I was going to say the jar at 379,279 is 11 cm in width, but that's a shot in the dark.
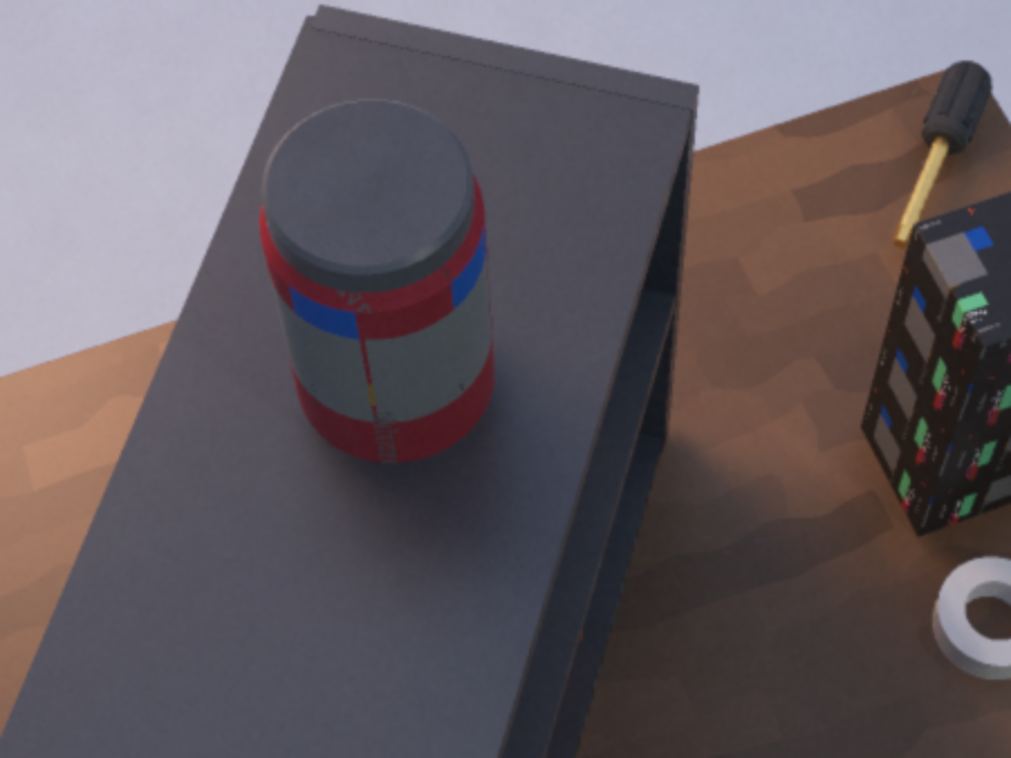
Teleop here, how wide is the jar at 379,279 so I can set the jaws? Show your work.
Depth ≈ 67.7 cm
Endpoints: (275, 287), (488, 273)
Apparent span = sqrt((488 - 275)^2 + (287 - 273)^2) = 213 px
Focal length ≈ 2070 px
Physical span = depth * apparent span / focal length = 67.7 * 213 / 2070 = 7.0 cm
